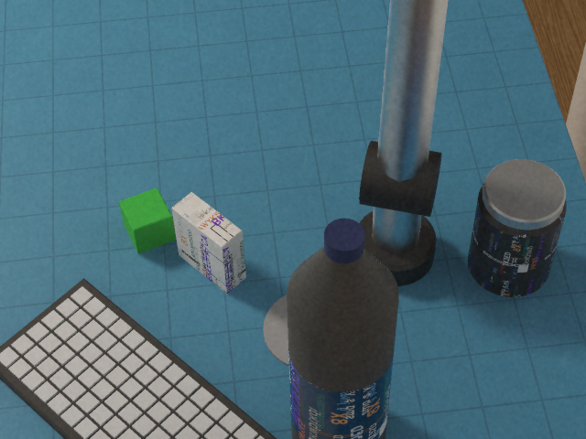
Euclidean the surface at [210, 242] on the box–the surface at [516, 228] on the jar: 29.4 cm.
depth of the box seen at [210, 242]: 117.9 cm.
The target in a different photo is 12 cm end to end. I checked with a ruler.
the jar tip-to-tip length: 14.3 cm.
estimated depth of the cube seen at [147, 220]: 123.5 cm.
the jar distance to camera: 113.1 cm.
